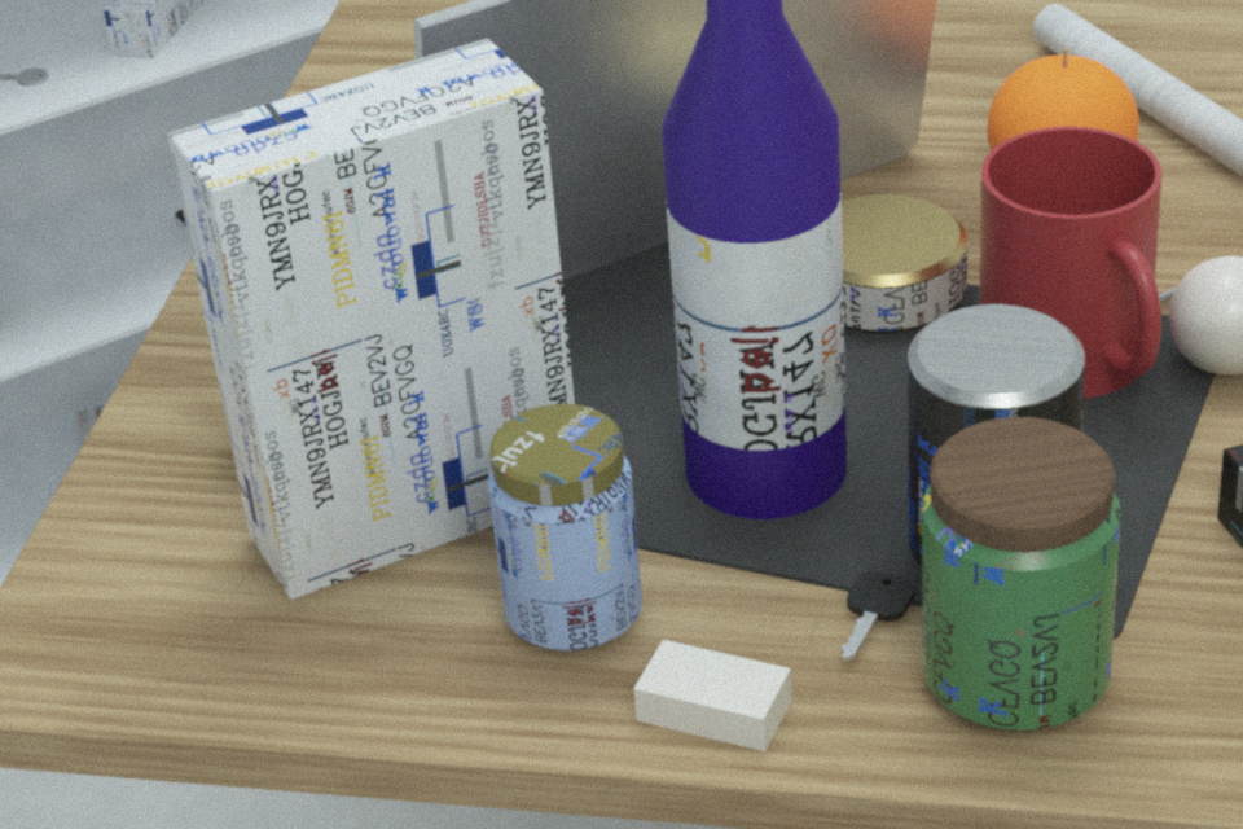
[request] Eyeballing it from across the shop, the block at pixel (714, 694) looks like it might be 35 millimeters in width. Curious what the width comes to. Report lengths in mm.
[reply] 37 mm
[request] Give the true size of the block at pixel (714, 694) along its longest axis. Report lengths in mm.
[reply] 61 mm
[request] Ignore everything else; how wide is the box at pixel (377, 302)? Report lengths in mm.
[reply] 155 mm
